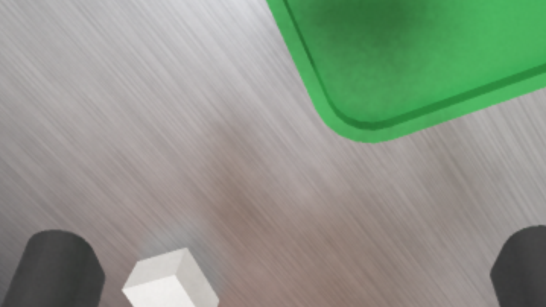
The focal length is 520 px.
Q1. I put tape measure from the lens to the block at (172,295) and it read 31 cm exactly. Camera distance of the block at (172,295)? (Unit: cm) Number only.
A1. 31

